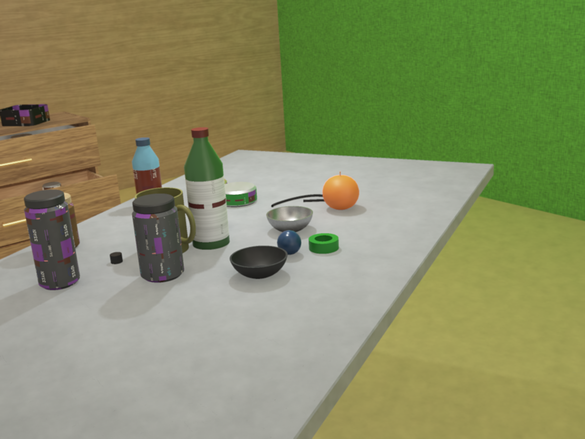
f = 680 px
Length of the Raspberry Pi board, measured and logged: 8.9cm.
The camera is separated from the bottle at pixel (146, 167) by 143.8cm.
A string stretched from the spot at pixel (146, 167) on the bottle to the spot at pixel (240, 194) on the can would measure 20.9cm.
